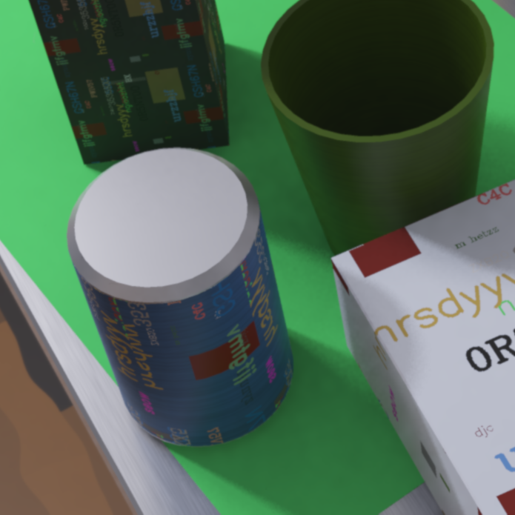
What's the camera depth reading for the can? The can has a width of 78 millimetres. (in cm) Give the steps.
Actual span = 7.8 cm (given)
Endpoints: (96, 327), (272, 268)
Span in the image = sqrt((272 - 96)^2 + (327 - 268)^2) = 186 px
Focal length: about 1780 px
Depth = focal length * actual span / span in the image = 1780 * 7.8 / 186 = 74.6 cm
